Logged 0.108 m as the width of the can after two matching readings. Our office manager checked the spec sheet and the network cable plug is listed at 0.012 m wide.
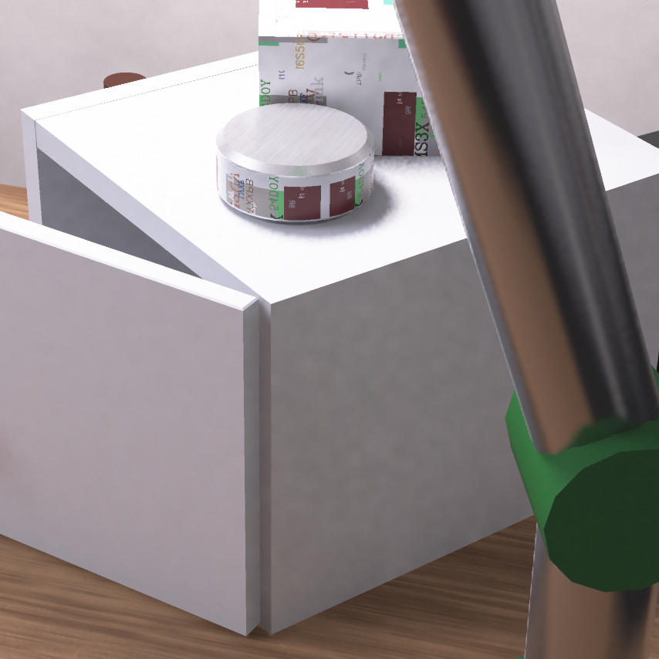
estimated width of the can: 0.108 m
